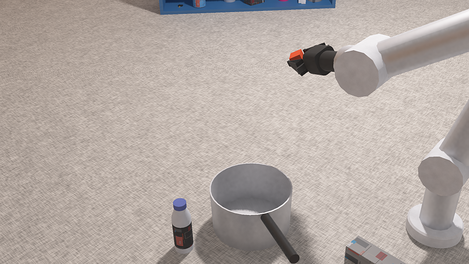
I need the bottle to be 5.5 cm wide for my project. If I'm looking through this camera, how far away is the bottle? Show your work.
Actual size: about 4.5 cm
Edge pixels: (172, 227), (191, 224)
Size in pixels = sqrt((191 - 172)^2 + (227 - 224)^2) = 19 px
Focal length: about 510 px
Distance from the camera = focal length * actual size / size in pixels = 510 * 4.5 / 19 = 120.8 cm
